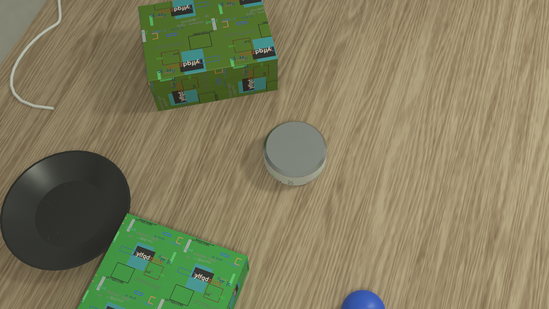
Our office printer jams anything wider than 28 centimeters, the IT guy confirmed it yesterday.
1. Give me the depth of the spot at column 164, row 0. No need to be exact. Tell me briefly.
Estimated at 90 centimeters.
